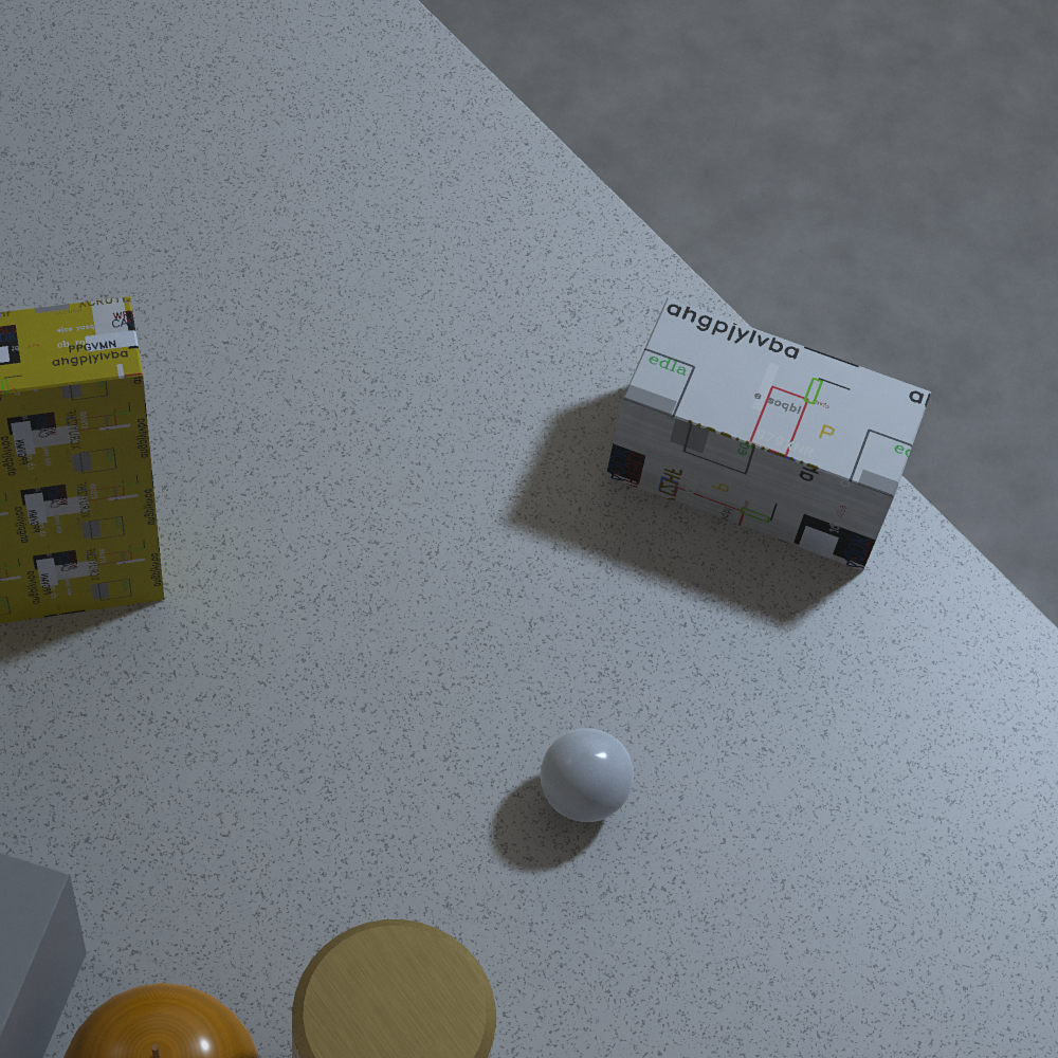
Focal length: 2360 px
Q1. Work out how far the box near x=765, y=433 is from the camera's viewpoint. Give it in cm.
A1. ~104.6 cm

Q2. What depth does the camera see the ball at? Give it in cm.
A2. ~98.5 cm

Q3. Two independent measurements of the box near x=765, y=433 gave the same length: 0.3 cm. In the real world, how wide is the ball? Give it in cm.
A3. ~3.9 cm

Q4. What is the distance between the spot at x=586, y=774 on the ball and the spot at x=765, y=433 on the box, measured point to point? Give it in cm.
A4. ~17.7 cm

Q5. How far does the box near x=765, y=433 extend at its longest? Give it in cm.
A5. About 12.6 cm, going by the photo. Is 0.3 cm a typo?

